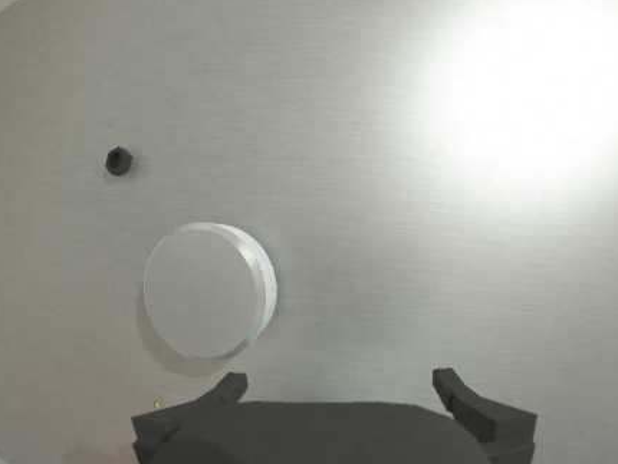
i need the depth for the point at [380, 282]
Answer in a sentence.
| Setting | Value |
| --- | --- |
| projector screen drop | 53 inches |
The distance between the lens and the point at [380, 282] is 8.2 inches.

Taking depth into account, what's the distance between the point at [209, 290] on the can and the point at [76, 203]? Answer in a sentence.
Measured in 3D, the distance from the point at [209, 290] on the can to the point at [76, 203] is 6.6 inches.

